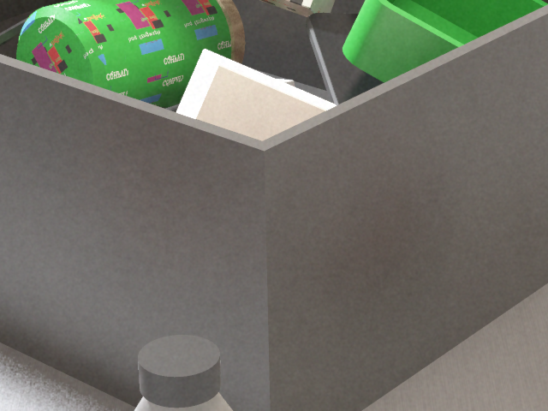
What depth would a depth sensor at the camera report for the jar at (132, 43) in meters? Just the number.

1.112

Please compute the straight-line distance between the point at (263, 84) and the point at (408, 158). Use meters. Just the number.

0.091

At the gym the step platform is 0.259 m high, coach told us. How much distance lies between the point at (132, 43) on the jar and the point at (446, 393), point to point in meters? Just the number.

0.355

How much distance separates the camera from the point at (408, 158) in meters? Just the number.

0.84

